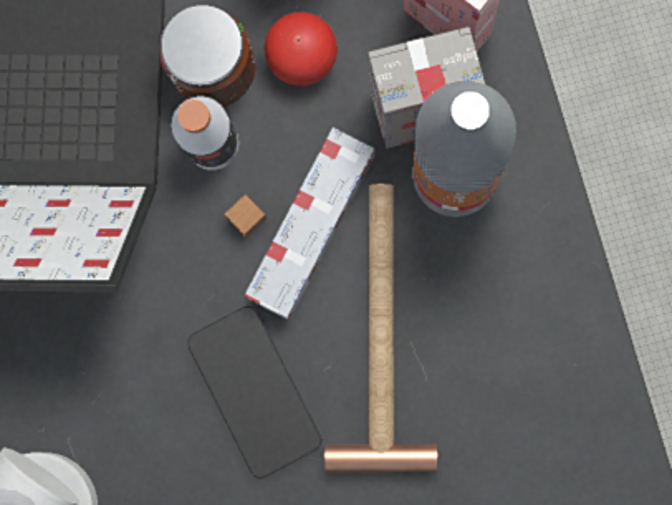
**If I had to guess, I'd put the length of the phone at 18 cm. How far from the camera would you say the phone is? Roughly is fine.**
144 cm

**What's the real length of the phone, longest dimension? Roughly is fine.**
16 cm

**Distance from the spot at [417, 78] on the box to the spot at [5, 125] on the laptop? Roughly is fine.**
46 cm

